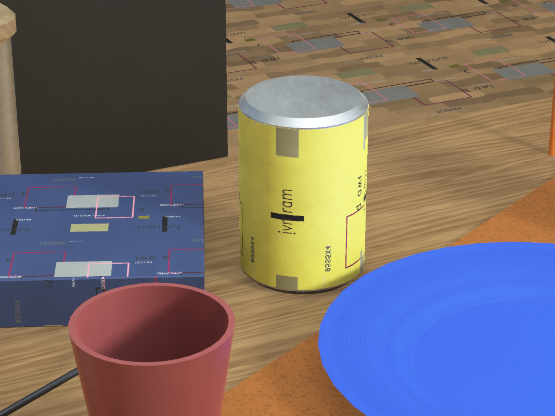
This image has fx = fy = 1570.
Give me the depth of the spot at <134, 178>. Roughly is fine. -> 98 cm
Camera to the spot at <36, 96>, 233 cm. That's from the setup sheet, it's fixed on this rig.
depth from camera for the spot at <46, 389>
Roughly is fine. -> 80 cm
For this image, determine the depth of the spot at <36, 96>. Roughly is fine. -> 233 cm
